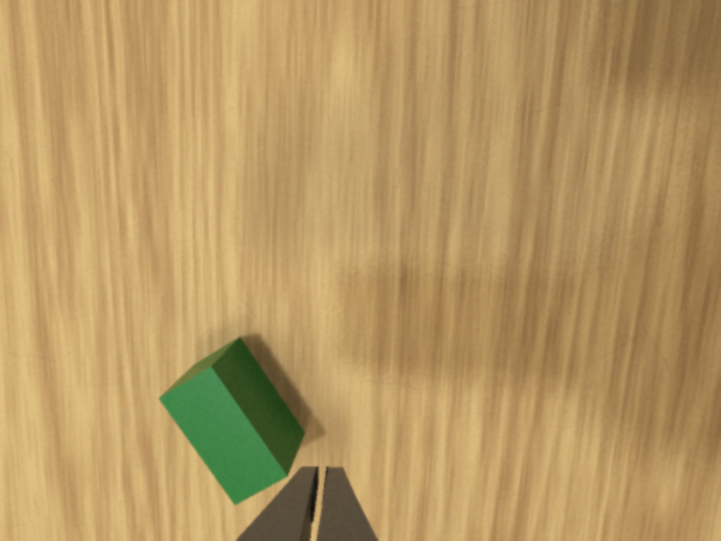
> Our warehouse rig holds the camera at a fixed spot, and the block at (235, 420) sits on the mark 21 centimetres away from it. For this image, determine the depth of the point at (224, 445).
21.2 centimetres.
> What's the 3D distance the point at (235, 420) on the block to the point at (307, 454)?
It comes to 4.9 centimetres.
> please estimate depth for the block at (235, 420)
The depth is 21 centimetres.
